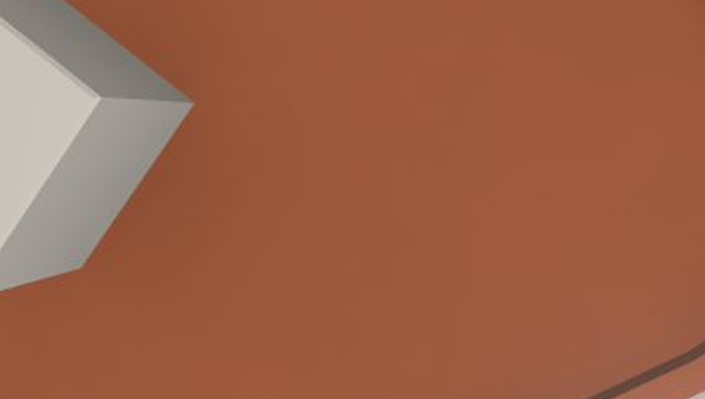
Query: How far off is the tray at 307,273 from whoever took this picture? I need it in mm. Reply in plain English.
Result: 200 millimeters from the camera.
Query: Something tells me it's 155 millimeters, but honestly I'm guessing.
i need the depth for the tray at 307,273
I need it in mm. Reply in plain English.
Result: 200 millimeters, roughly.
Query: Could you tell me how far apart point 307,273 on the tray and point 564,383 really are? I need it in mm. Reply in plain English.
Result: Roughly 52 millimeters in a straight line.
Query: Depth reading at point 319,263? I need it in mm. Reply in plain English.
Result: Around 199 millimeters.
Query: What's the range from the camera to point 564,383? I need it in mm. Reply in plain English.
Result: It's 190 millimeters away.
